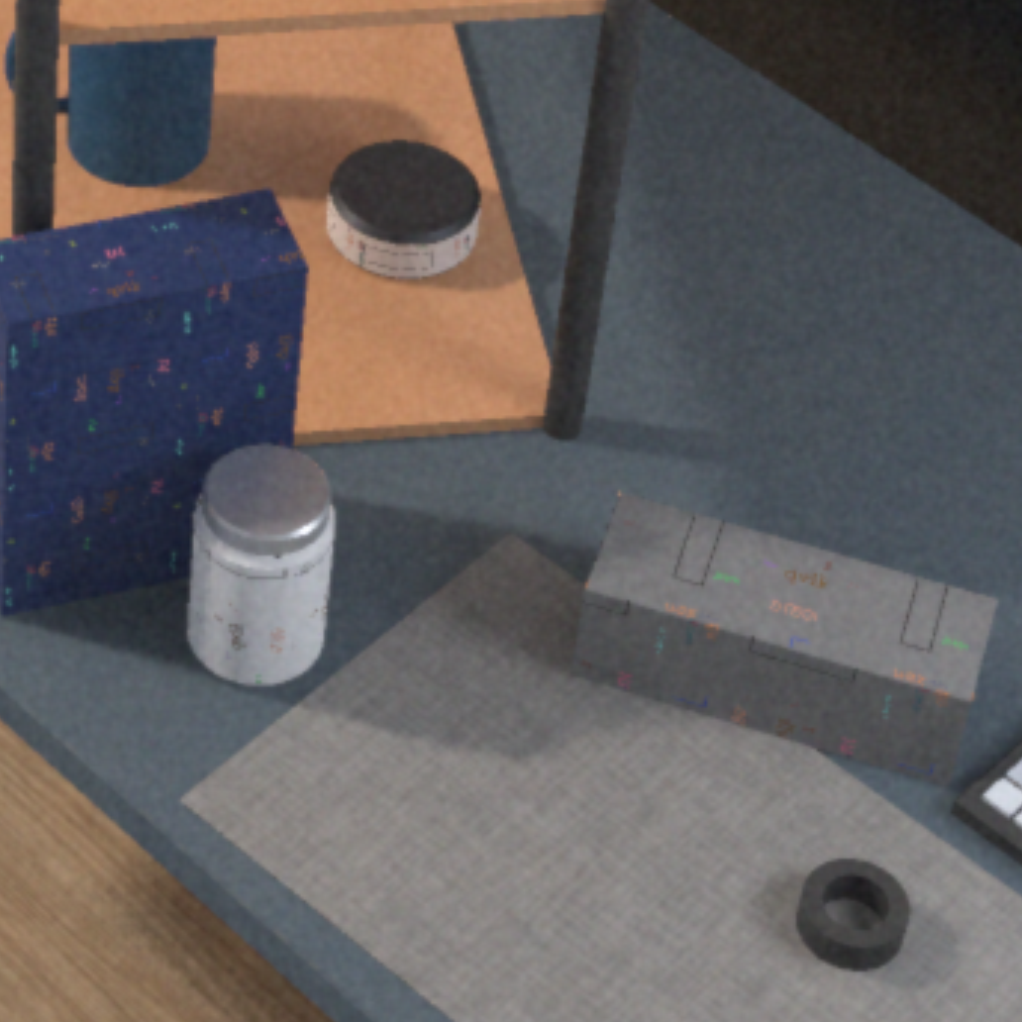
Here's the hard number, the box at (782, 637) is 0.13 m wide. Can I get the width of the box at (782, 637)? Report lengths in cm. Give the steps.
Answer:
True size = 13.0 cm, as given
There's nothing to calculate: the width is 13.0 cm.
